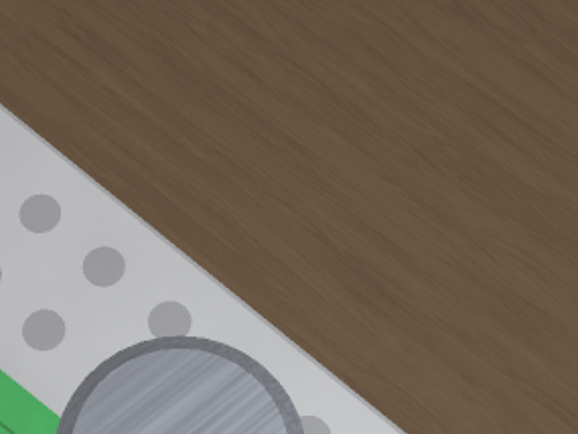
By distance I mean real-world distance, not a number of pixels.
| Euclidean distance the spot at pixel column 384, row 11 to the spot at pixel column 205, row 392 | 114 cm |
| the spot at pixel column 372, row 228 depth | 126.2 cm |
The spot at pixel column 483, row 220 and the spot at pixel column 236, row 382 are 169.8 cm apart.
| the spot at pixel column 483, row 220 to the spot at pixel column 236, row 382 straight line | 169.8 cm |
